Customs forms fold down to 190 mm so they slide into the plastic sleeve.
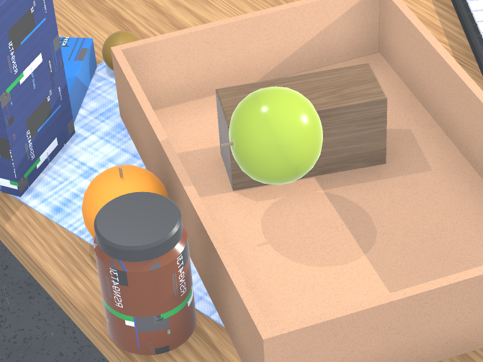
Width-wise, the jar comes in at 65 mm.
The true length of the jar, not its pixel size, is 121 mm.
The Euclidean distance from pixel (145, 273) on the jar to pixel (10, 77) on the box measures 241 mm.
